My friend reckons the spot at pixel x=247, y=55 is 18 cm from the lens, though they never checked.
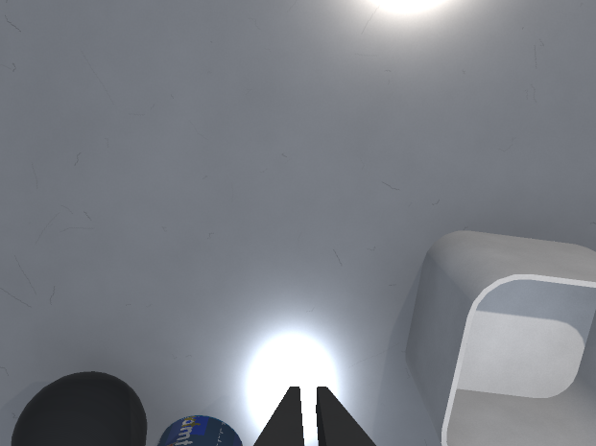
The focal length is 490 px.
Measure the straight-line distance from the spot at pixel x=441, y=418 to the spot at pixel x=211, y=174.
Approximately 16.5 cm.
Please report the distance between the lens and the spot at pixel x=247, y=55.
The spot at pixel x=247, y=55 sits about 24.8 cm away.
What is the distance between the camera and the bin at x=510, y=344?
28.2 cm or so.
